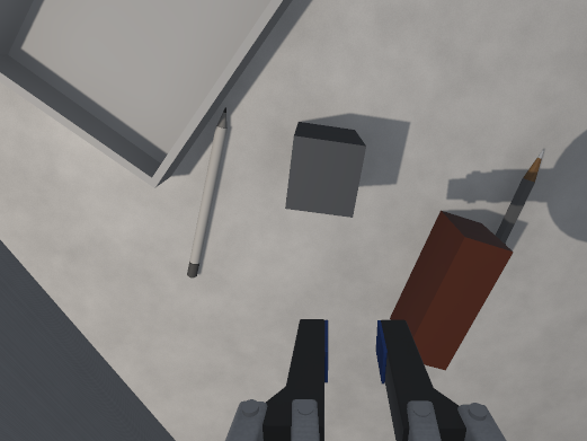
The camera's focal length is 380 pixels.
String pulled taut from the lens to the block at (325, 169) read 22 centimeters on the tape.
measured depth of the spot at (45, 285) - 34 centimeters.
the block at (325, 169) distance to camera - 22 centimeters.
